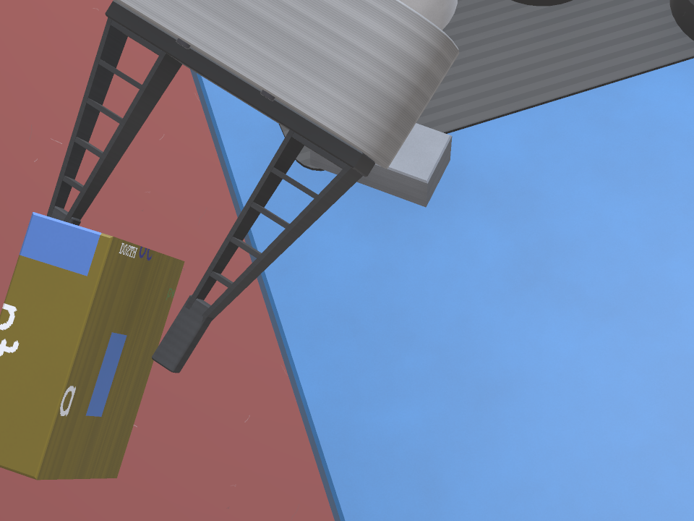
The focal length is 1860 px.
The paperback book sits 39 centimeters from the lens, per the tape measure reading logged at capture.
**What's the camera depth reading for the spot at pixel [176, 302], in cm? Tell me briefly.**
It's 171.3 centimeters away.

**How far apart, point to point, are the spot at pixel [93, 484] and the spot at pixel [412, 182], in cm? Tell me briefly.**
~68.1 centimeters

